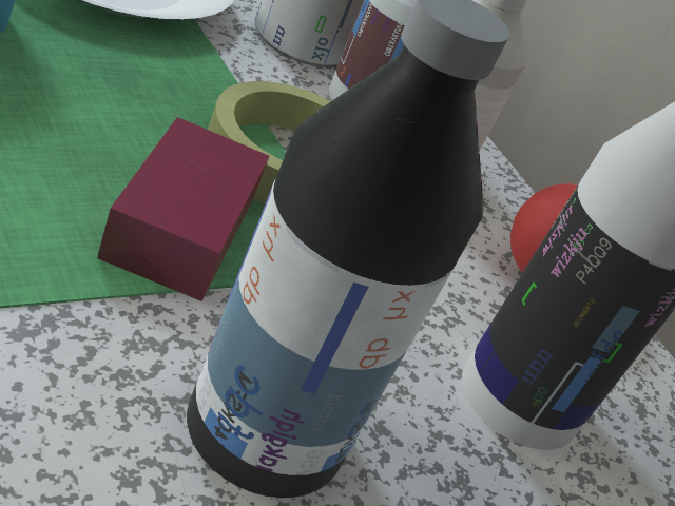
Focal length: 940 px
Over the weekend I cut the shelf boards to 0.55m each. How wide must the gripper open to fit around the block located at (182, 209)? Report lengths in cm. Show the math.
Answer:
Depth ≈ 44.1 cm
Edges: (127, 183), (237, 230)
Span in pixels = √((237 - 127)² + (230 - 183)²) = 120 px
Actual span = depth × span in pixels / focal length = 44.1 × 120 / 940 = 5.6 cm
